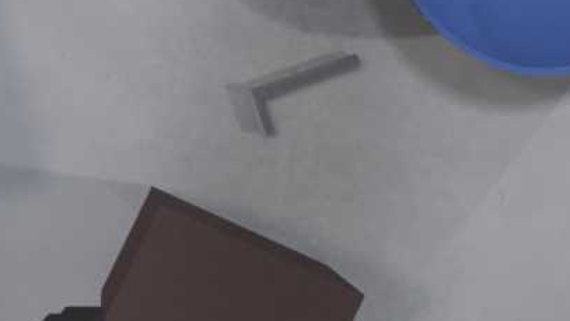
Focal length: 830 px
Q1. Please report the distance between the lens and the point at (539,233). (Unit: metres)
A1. 0.414

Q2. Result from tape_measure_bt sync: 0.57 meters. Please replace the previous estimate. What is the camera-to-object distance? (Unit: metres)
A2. 0.57

